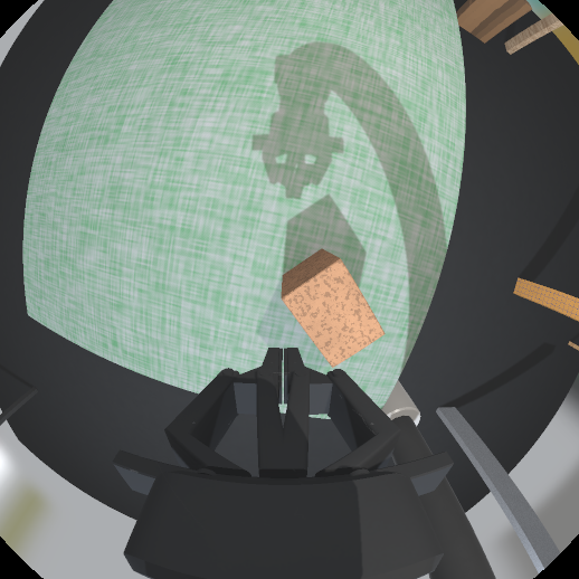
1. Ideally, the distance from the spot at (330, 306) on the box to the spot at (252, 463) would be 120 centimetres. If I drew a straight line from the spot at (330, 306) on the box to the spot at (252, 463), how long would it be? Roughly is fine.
Just about 162 centimetres.
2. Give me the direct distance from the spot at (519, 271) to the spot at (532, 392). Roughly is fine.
roughly 156 centimetres
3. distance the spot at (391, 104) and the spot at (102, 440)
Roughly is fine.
~259 centimetres
